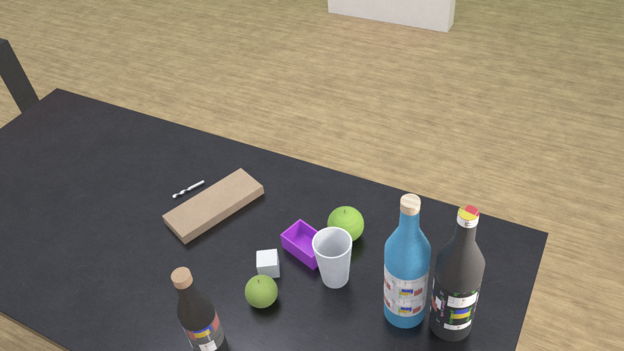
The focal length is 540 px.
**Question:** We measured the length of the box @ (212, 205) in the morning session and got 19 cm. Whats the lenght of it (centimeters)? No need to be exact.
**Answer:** 19 cm

